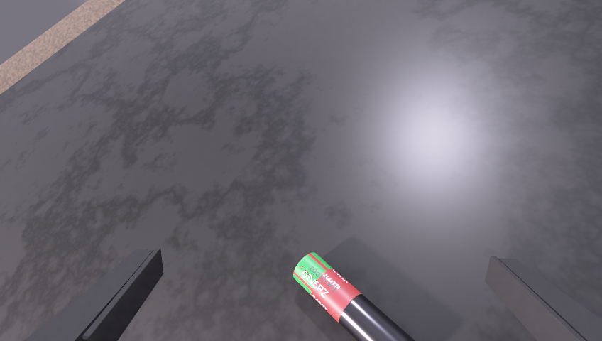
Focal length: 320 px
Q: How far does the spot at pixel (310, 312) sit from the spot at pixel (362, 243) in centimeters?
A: 4.8
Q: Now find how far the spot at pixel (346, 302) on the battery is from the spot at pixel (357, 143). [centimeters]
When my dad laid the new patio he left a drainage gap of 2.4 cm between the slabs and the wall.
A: 11
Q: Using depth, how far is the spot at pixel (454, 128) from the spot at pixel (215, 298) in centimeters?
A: 18.6
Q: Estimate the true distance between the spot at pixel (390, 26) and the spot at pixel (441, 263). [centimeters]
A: 20.7
